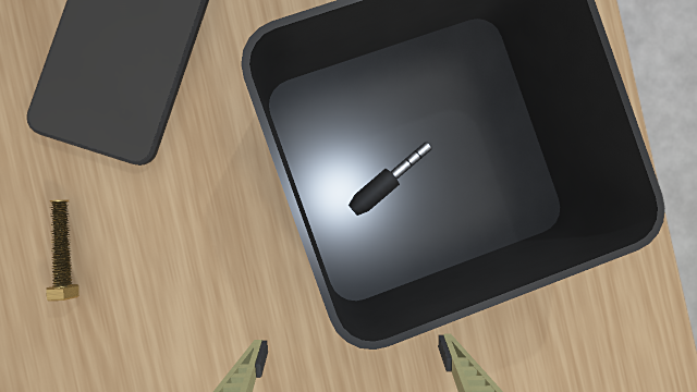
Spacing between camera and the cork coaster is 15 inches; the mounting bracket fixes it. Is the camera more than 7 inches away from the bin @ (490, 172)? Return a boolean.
True
